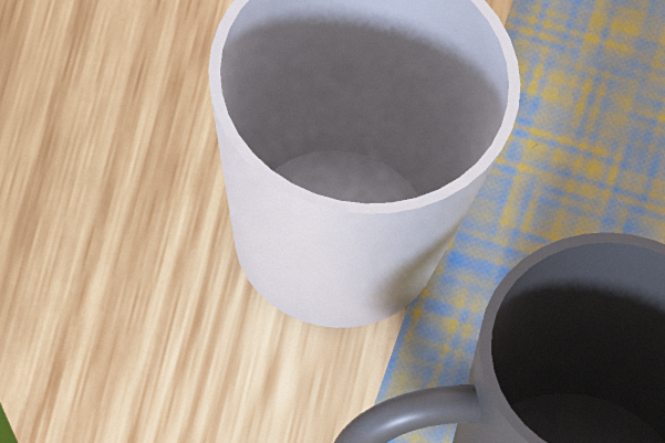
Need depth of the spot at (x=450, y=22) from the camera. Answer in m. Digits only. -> 1.177
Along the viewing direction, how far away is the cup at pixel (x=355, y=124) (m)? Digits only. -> 1.226
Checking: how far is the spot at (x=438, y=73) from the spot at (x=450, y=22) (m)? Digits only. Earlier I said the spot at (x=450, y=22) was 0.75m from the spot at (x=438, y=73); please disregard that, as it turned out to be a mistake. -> 0.021
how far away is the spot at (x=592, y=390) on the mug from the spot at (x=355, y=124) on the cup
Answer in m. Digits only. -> 0.101
